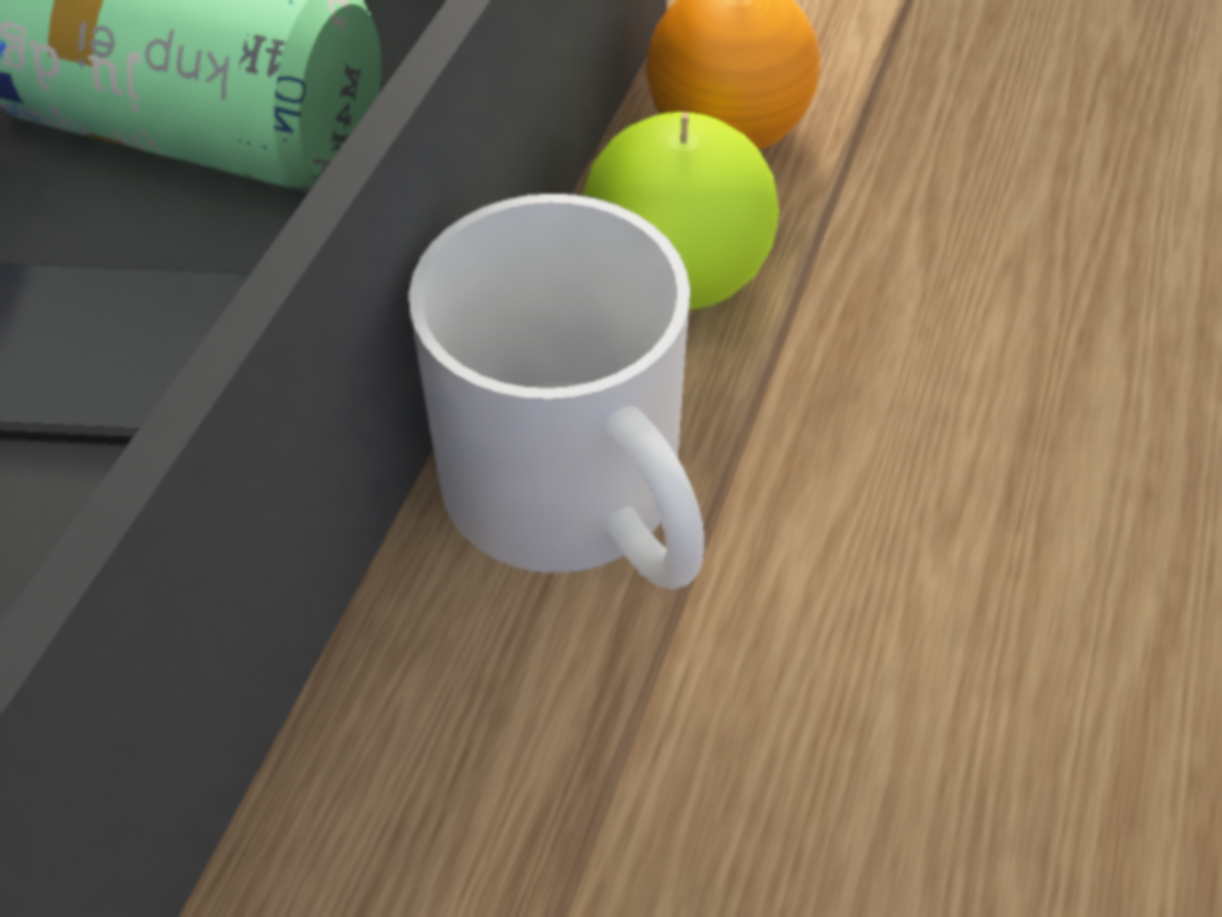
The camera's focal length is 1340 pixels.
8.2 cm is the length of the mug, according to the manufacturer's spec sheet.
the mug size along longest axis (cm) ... 8.2
